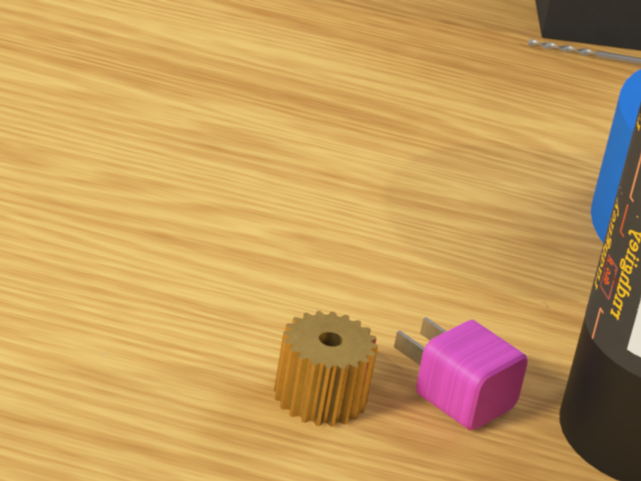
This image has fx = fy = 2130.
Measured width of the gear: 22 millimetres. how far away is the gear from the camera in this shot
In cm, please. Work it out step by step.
True size ≈ 2.2 cm, as given
Endpoints: (278, 359), (371, 377)
Size in pixels = sqrt((371 - 278)^2 + (377 - 359)^2) = 95 px
Depth = focal length * true size / size in pixels = 2130 * 2.2 / 95 = 49.3 cm
